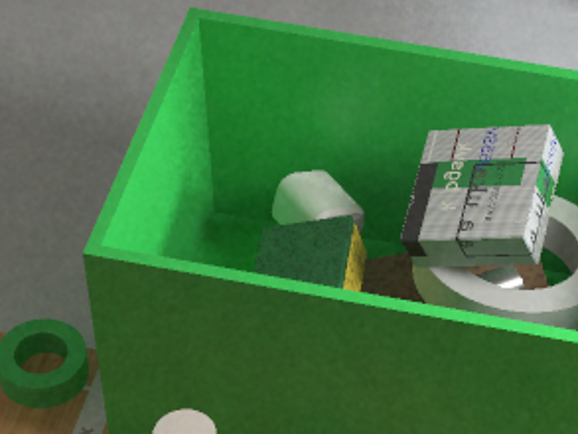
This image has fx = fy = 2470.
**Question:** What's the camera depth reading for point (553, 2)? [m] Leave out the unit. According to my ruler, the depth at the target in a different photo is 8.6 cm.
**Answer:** 1.7

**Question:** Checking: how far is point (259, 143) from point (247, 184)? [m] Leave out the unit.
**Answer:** 0.04

